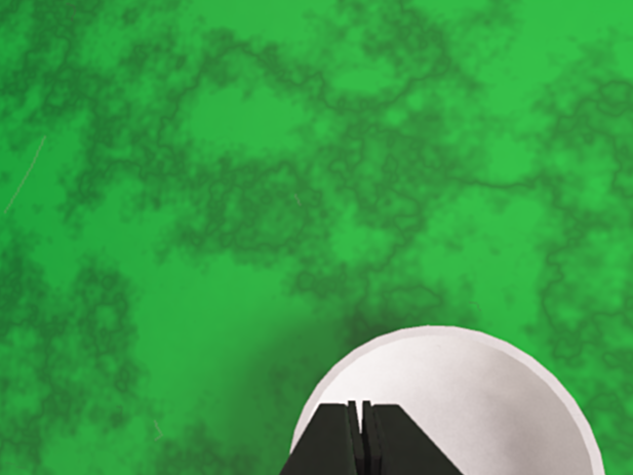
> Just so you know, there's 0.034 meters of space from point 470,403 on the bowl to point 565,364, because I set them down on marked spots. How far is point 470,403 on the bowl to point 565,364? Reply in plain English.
Straight line: 0.034 meters.
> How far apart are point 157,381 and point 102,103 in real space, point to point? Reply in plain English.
Straight line: 0.12 meters.
